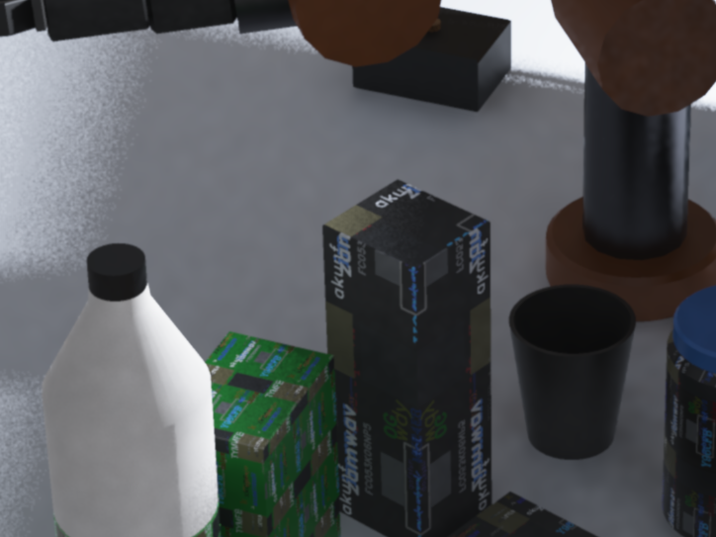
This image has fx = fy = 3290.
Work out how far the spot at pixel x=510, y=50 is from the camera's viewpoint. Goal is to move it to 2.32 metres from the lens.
2.42 metres
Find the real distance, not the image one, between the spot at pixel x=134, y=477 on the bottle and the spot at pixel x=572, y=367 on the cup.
0.38 metres
